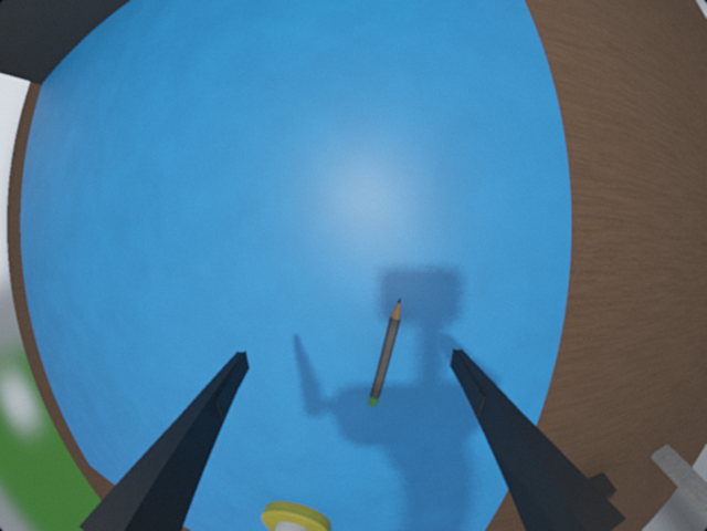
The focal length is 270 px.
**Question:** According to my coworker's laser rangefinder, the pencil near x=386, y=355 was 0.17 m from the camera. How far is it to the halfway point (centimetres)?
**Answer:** 8.5 cm

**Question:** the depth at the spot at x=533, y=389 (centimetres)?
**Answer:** About 16.8 cm

